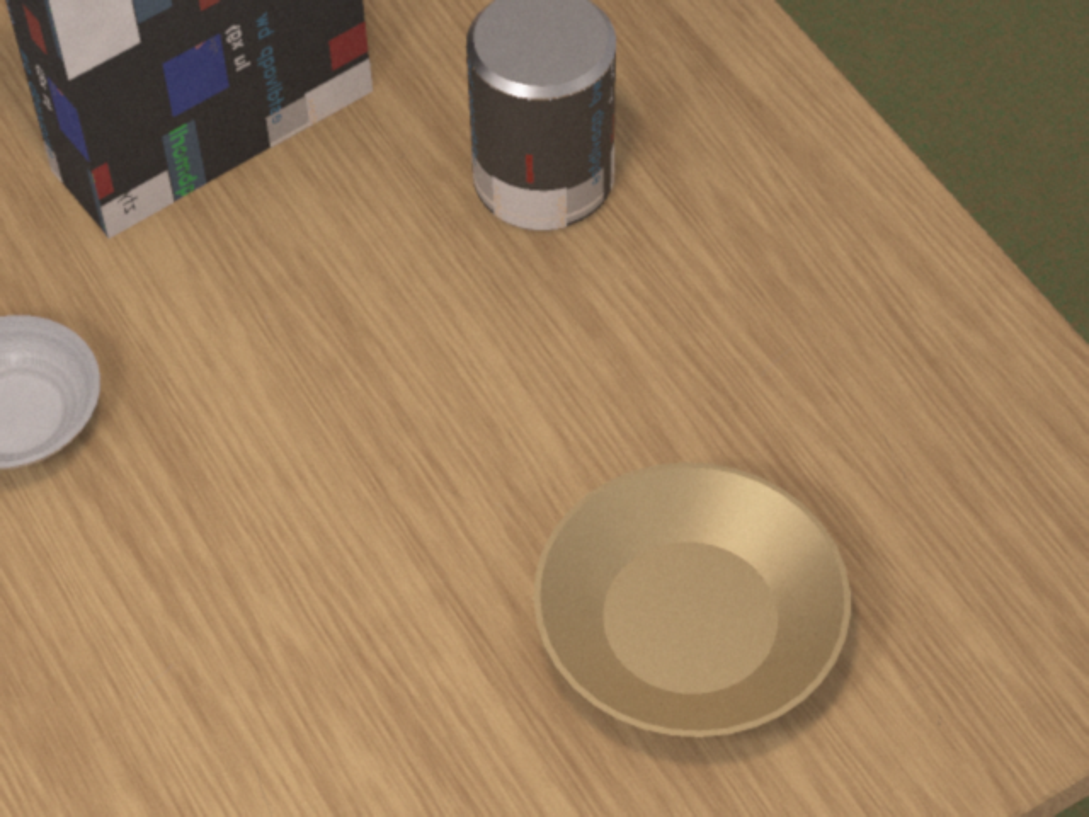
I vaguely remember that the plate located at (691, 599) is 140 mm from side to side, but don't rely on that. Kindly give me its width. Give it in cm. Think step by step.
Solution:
Distance ≈ 112.6 cm
Opposite edges: (535, 599), (849, 599)
Size in pixels = 849 - 535 = 314 px
Focal length ≈ 2460 px
Actual size = distance · size in pixels / focal length = 112.6 · 314 / 2460 = 14.4 cm
